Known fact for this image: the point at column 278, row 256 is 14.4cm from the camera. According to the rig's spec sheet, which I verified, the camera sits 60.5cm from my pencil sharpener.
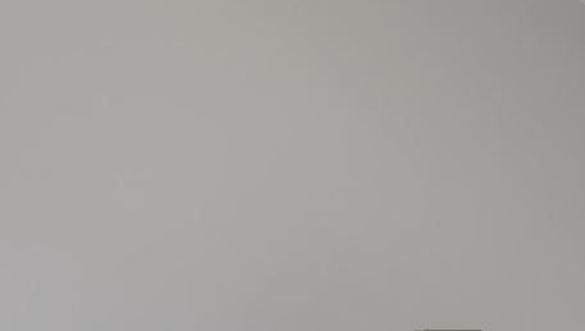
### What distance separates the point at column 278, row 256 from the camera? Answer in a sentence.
The point at column 278, row 256 has a depth from the camera of 14.4cm.

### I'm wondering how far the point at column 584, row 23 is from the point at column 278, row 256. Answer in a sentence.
Measured in 3D, the distance from the point at column 278, row 256 to the point at column 584, row 23 is 5.7cm.

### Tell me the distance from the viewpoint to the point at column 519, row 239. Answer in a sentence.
The distance from the camera to the point at column 519, row 239 is 14.1cm.

